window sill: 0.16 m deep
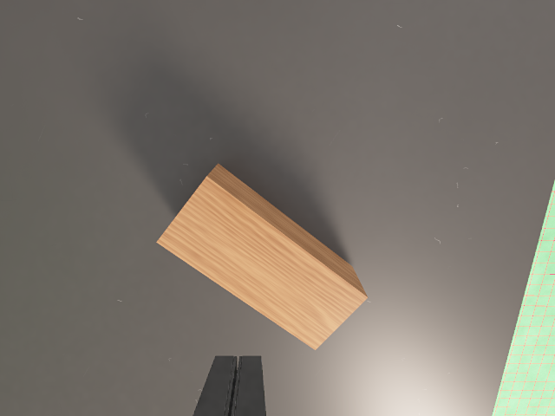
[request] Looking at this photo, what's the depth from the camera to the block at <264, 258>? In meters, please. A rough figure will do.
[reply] 0.17 m from the camera.
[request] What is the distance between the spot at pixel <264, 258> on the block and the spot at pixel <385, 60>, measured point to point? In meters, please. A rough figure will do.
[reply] My estimate is 0.12 m.
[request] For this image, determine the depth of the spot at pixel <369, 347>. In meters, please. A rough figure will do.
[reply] The depth is 0.24 m.
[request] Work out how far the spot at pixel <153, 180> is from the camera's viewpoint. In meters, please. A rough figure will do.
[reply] Maybe 0.2 m.
